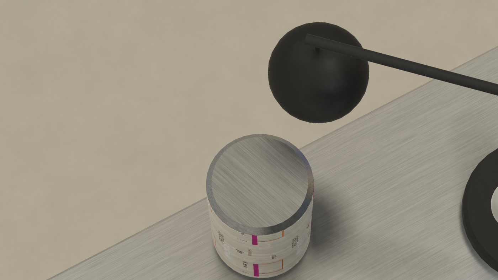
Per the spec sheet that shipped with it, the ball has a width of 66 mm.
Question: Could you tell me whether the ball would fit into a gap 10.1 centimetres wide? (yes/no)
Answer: yes

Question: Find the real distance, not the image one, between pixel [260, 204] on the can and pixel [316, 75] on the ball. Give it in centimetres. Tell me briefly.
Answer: It comes to 10.5 centimetres.

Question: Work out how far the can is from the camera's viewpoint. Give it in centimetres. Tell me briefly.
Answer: It's 93.1 centimetres away.

